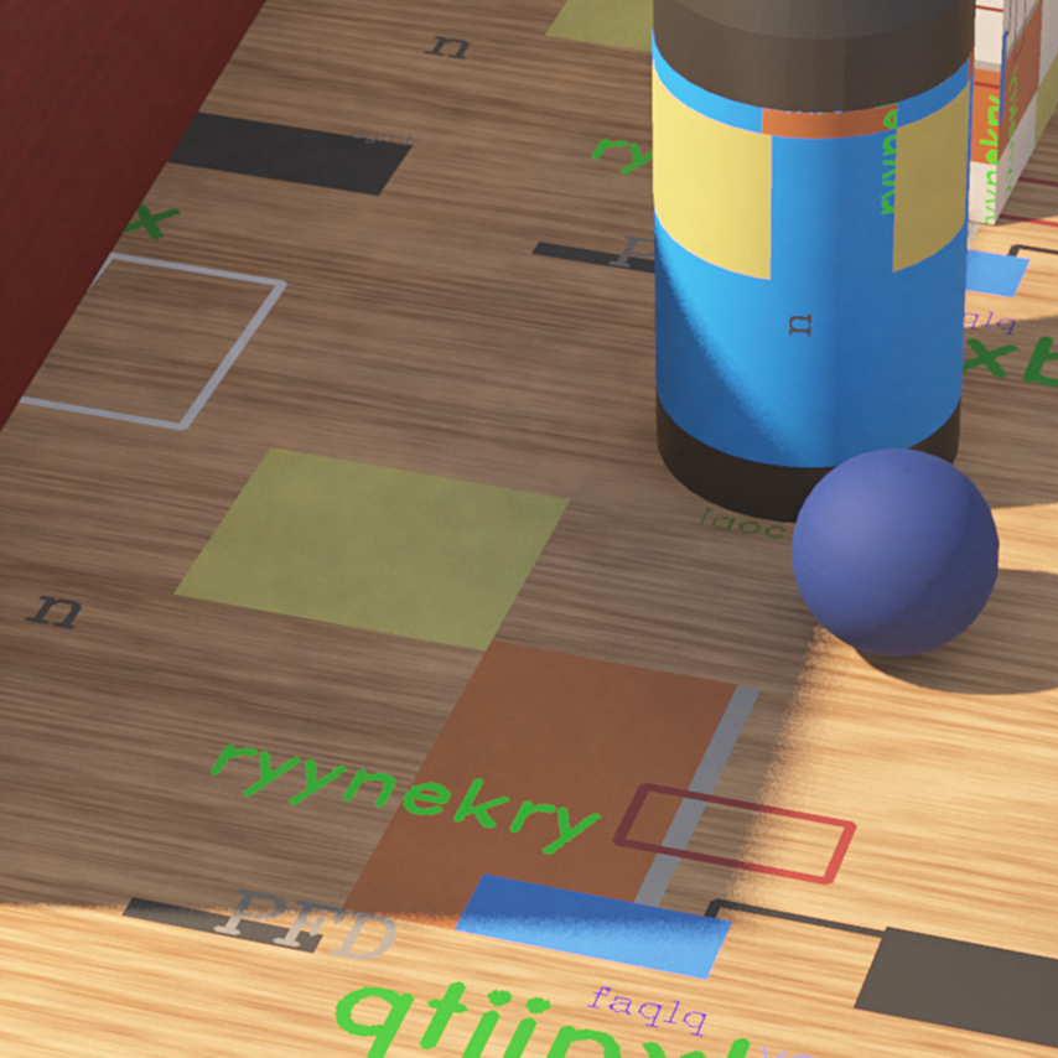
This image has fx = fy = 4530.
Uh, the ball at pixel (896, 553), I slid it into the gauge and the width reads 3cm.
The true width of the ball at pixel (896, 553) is 3cm.
